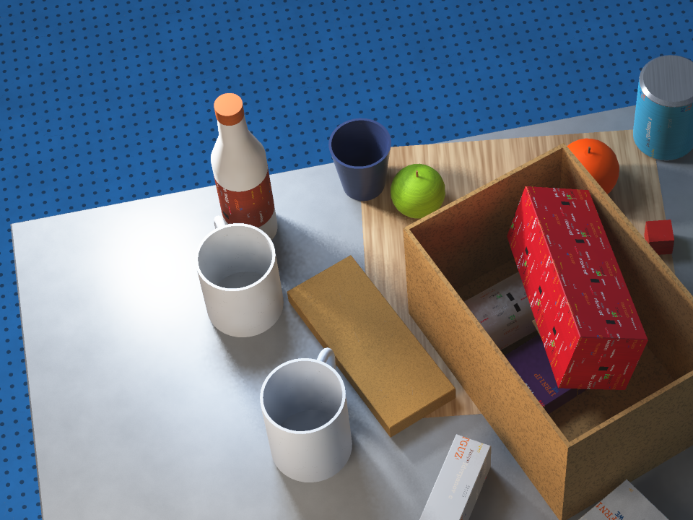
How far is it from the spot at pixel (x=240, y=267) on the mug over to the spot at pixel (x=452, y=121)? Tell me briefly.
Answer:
Estimated: 1.11m.
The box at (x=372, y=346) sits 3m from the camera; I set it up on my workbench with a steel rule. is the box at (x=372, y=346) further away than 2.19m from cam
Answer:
yes
